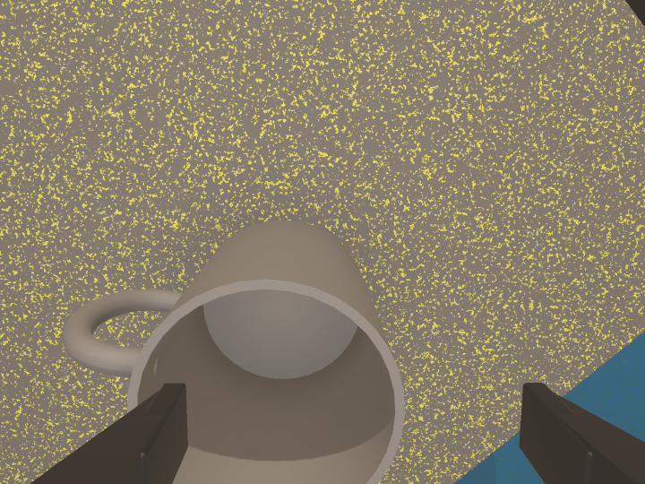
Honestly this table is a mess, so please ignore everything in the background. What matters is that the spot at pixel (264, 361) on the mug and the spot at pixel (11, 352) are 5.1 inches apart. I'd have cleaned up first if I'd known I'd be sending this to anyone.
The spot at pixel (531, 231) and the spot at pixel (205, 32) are 7.3 inches apart.
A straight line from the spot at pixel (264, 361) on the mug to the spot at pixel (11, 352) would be 5.1 inches long.
